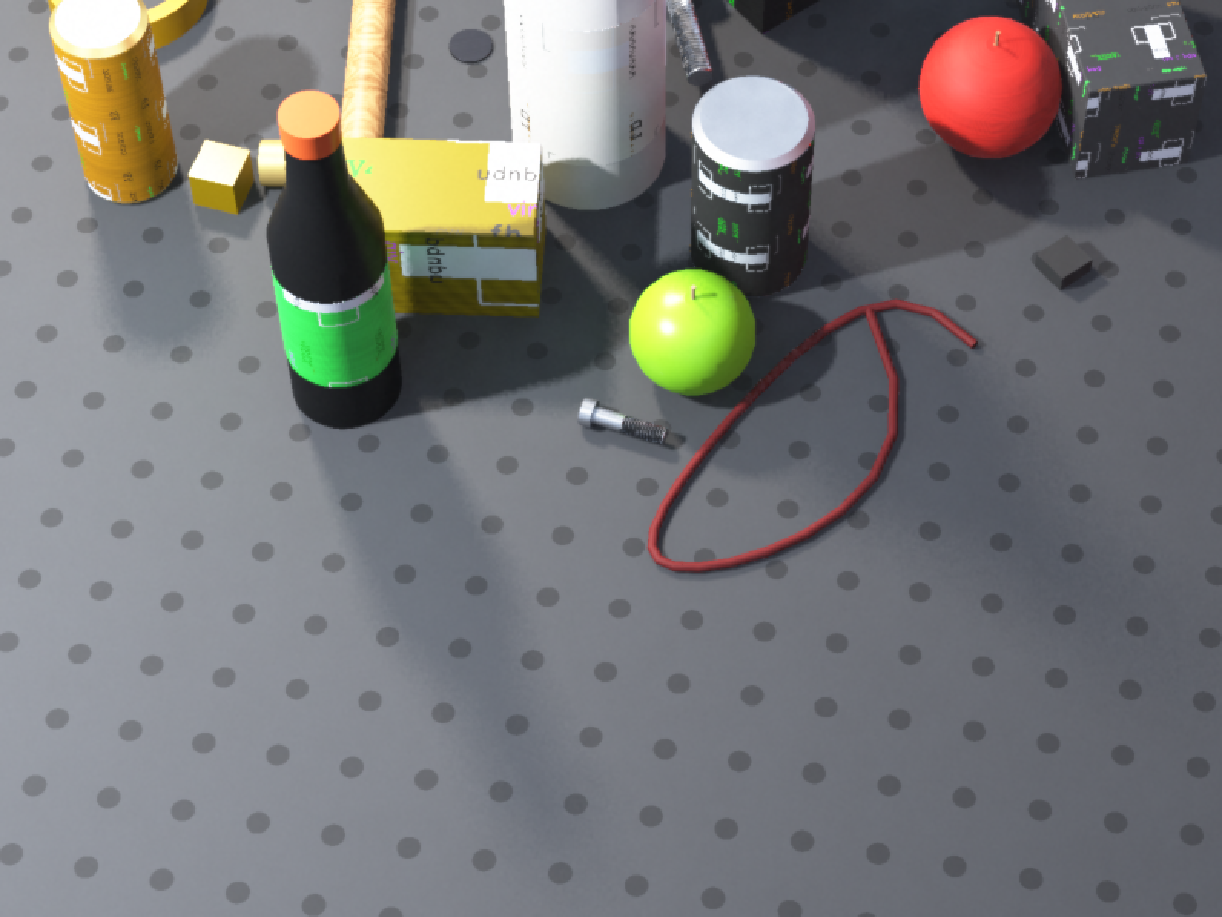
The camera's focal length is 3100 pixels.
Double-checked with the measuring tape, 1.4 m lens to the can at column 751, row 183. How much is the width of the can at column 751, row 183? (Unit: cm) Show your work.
Depth = 140.0 cm (your figure)
Edges: (692, 184), (810, 188)
Apparent size = sqrt((810 - 692)^2 + (188 - 184)^2) = 118 px
Actual size = depth * apparent size / focal length = 140.0 * 118 / 3100 = 5.3 cm
